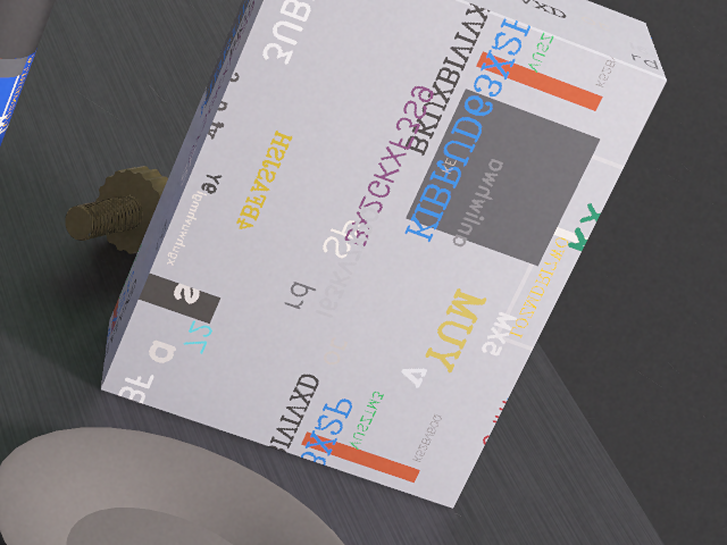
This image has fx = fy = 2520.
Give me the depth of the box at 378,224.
992 millimeters
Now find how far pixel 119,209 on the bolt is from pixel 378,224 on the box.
167 millimeters
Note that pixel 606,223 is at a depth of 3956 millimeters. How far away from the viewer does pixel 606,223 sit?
3956 millimeters
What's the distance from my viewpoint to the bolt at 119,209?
1114 millimeters
